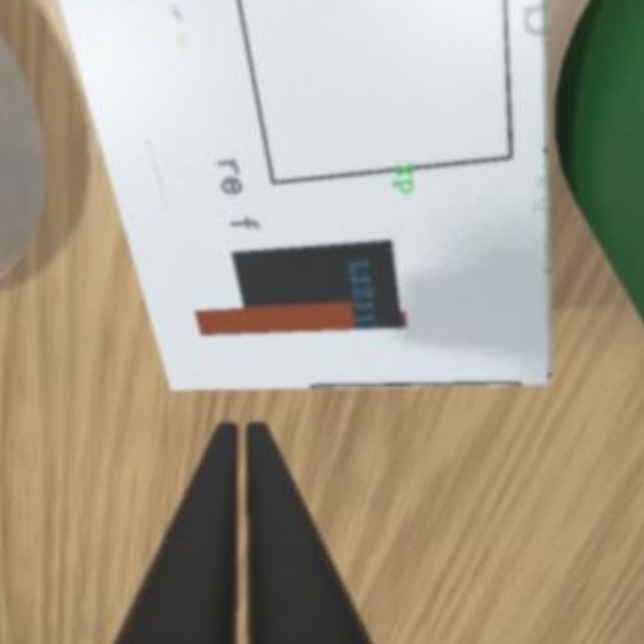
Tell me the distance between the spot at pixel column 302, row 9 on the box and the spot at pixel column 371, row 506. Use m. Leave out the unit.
0.137
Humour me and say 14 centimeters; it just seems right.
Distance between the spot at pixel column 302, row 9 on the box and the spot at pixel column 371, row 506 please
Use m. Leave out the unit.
0.137
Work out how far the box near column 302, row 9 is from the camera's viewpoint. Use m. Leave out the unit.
0.096
